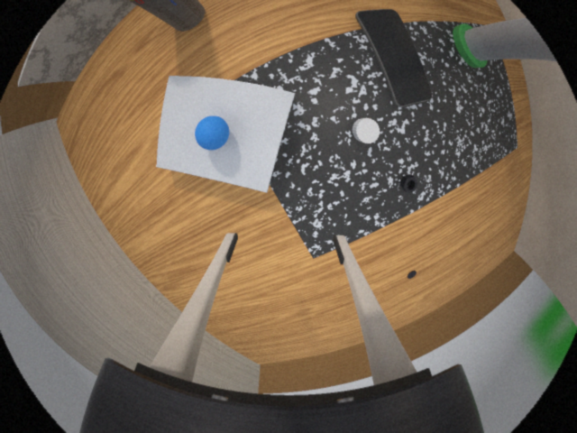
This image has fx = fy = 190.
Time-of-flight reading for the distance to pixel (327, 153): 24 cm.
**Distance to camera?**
24 cm

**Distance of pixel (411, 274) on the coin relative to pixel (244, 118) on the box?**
Approx. 42.7 cm

